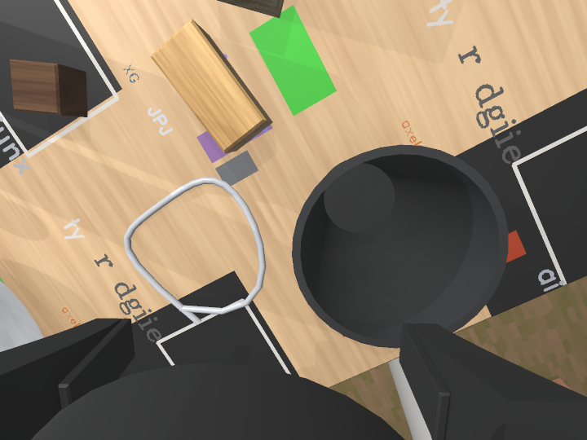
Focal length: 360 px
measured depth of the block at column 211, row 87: 19 centimetres.
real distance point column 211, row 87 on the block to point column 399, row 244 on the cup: 13 centimetres.
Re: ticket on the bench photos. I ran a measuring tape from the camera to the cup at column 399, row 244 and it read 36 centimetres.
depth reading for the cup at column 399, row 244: 36 centimetres.
